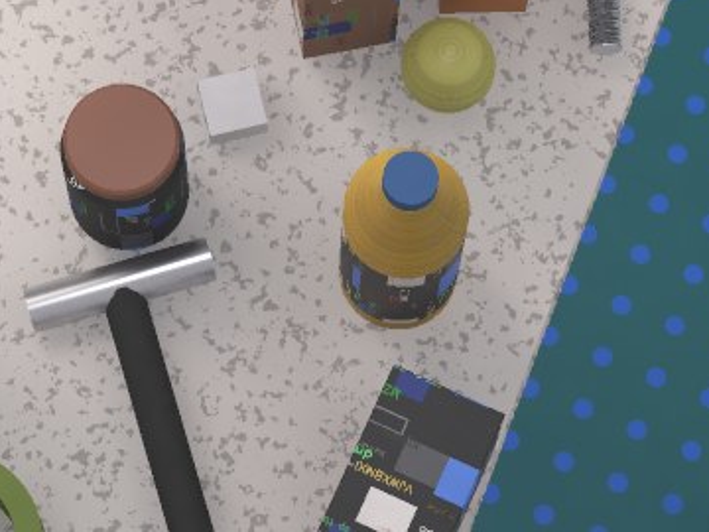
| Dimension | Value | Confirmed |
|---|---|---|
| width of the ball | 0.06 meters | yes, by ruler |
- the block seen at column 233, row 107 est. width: 0.04 meters
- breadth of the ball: 0.06 meters
